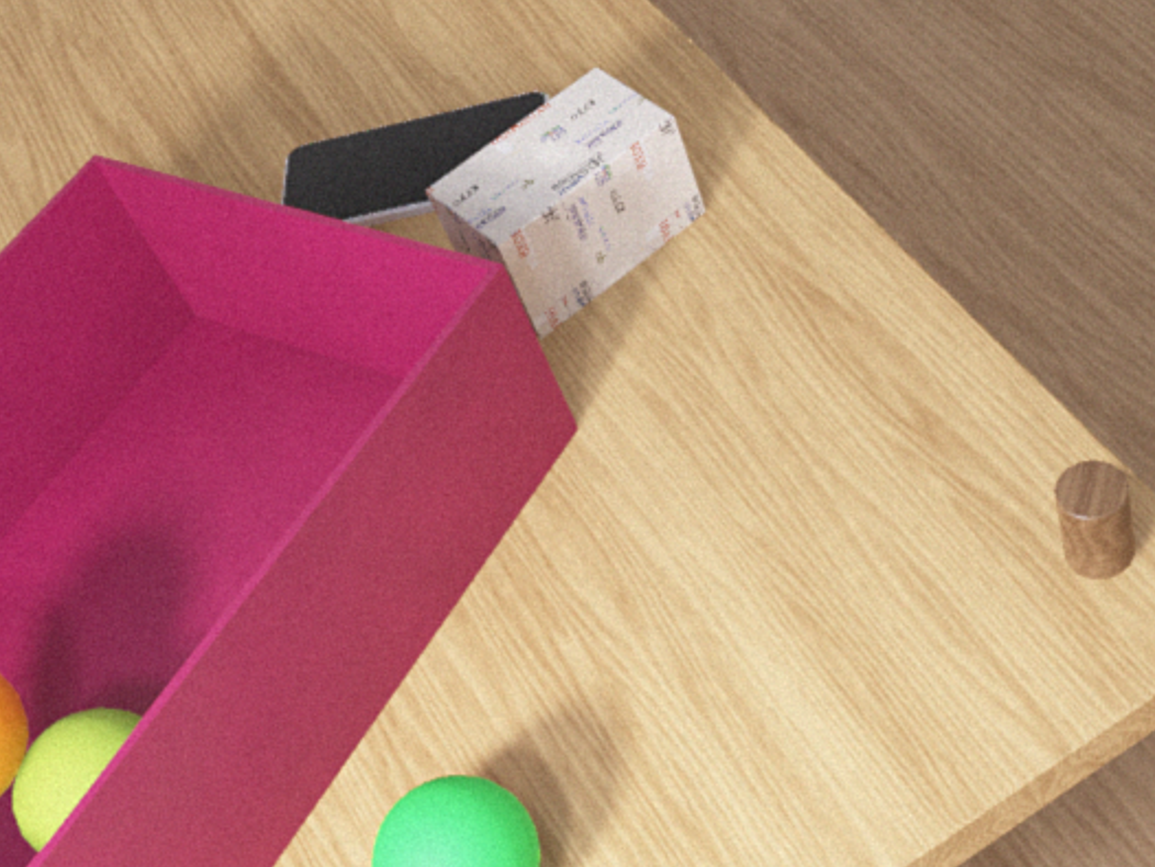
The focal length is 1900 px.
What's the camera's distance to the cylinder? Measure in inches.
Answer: 31.5 in
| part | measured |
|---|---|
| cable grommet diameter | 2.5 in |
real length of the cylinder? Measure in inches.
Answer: 2.1 in
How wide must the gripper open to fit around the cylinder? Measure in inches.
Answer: 1.2 in
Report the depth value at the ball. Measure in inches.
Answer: 29 in
